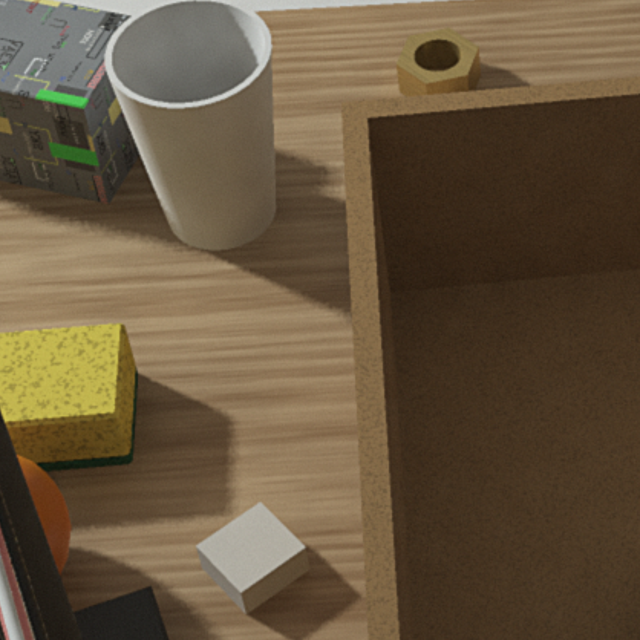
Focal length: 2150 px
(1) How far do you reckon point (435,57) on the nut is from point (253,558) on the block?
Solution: 0.33 meters
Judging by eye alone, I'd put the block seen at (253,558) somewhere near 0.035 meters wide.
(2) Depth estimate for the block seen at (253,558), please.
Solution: 0.917 meters
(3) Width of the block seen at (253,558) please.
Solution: 0.037 meters
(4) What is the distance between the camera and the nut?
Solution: 1.14 meters
